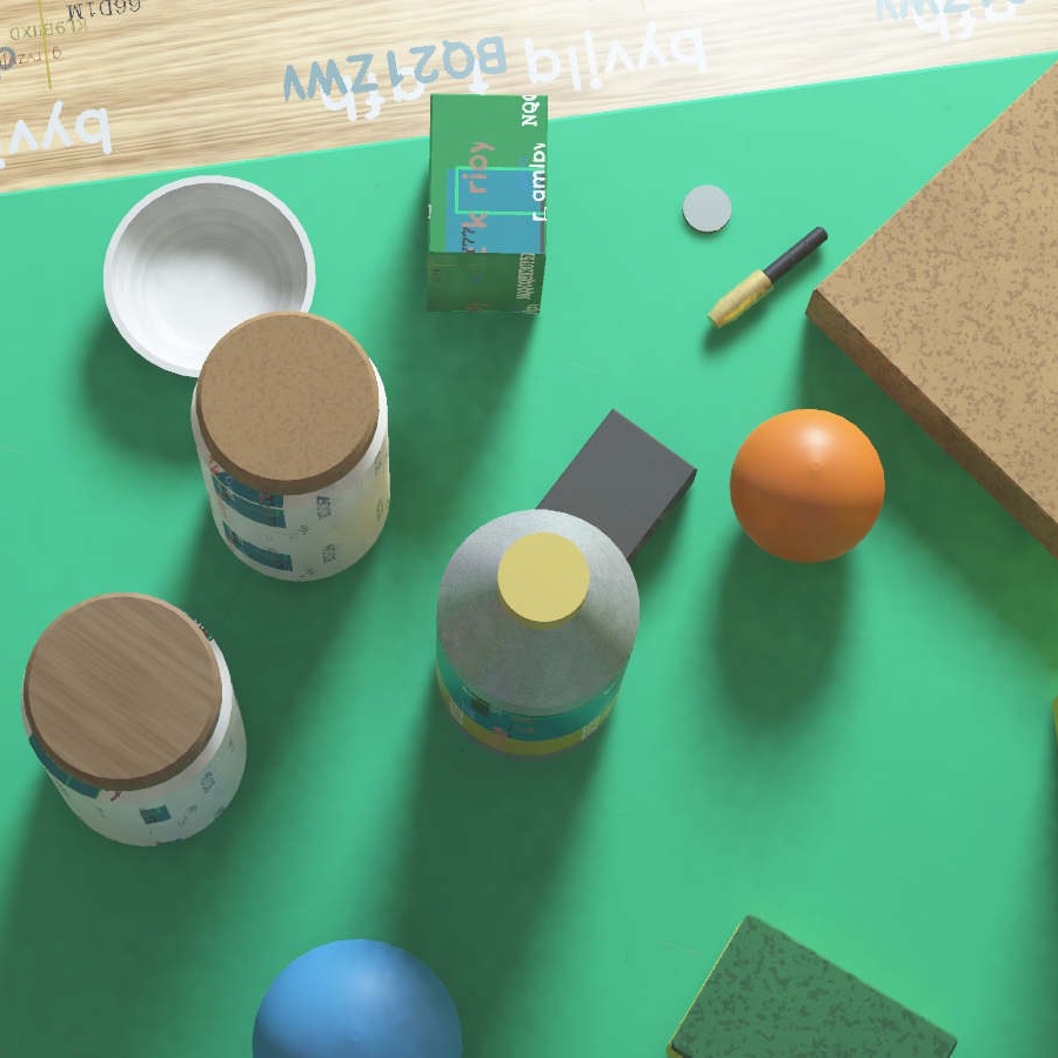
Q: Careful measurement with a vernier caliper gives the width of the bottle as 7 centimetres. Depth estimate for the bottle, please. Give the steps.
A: Real size ≈ 7.0 cm (given)
Edges: (436, 635), (635, 635)
Size in pixels = 635 − 436 = 199 px
Focal length ≈ 3400 px
Depth = focal length × real size / size in pixels = 3400 × 7.0 / 199 = 119.6 cm
